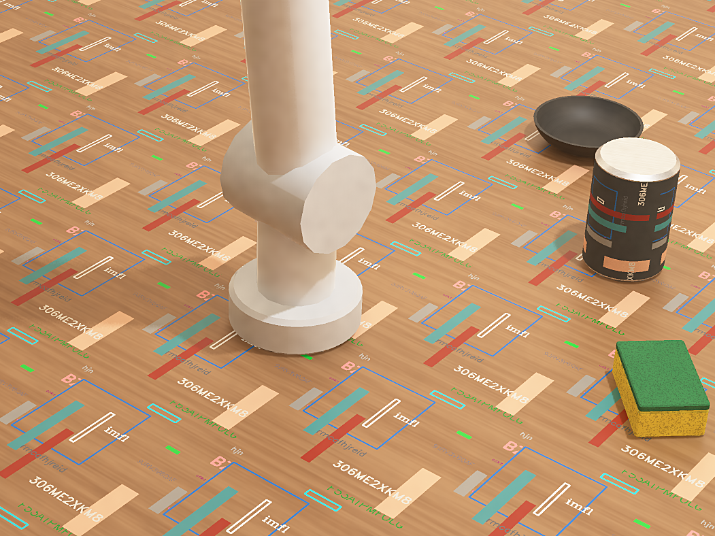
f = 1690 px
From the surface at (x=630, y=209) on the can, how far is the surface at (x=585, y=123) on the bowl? 30 cm
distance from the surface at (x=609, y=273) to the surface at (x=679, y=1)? 63 cm
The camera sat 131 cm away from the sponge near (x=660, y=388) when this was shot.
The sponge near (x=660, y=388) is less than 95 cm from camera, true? nope
